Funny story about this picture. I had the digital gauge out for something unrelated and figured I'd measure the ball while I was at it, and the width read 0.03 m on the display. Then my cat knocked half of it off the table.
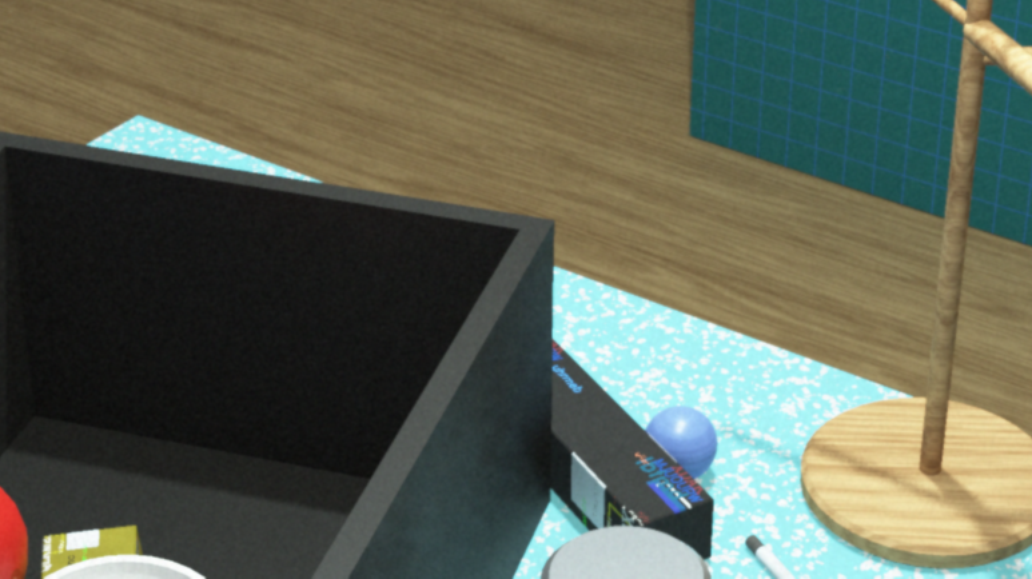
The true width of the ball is 0.03 m.
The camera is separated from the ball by 0.99 m.
